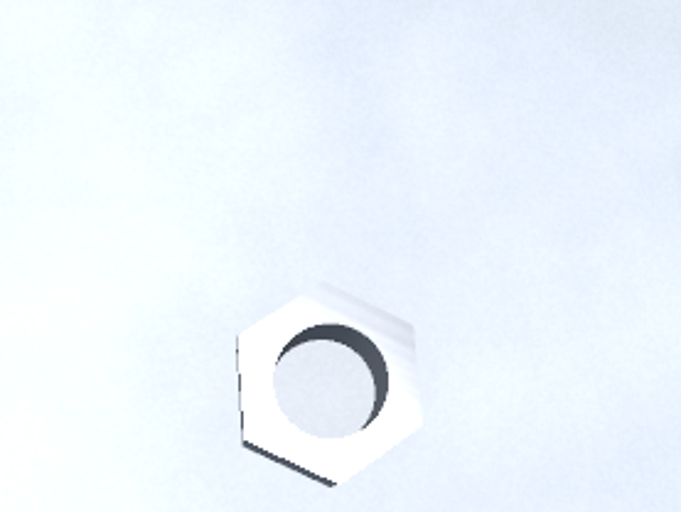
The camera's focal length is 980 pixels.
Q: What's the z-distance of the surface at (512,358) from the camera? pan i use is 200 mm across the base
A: 160 mm
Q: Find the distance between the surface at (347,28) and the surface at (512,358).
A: 63 mm
